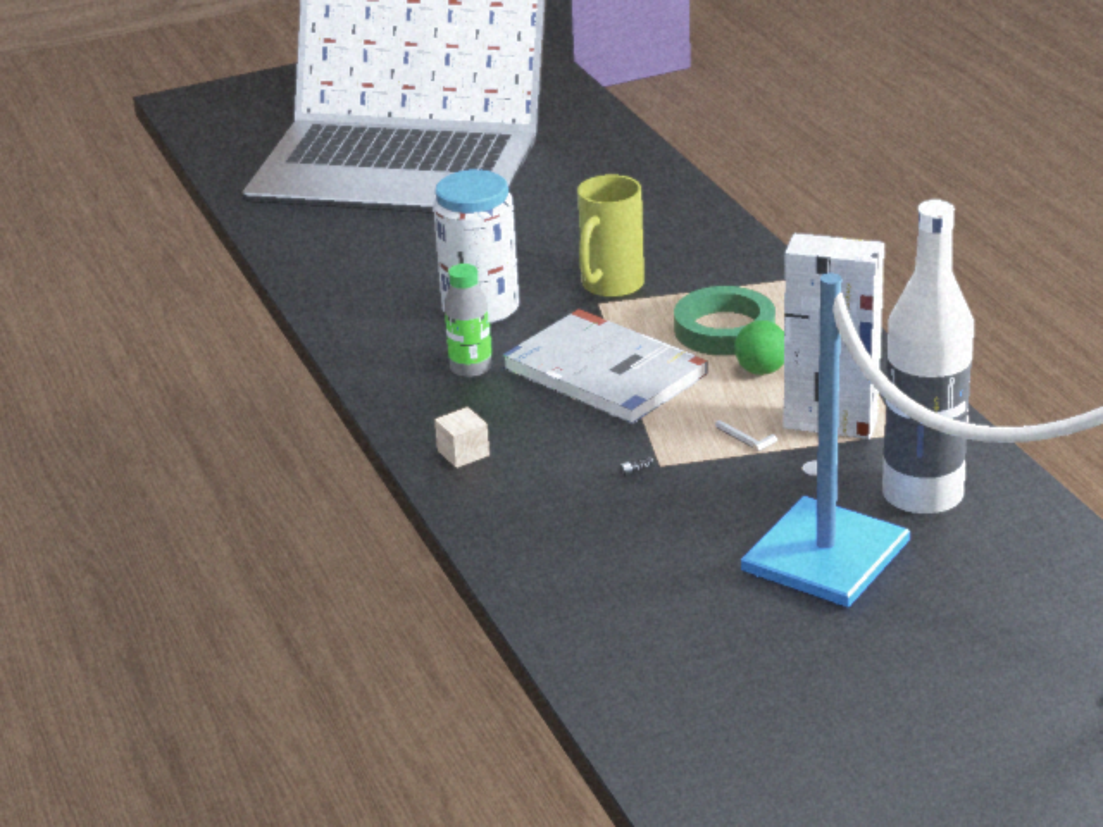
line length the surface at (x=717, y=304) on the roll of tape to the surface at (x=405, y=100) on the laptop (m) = 0.63
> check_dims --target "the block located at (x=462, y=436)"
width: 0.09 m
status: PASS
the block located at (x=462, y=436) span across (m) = 0.09
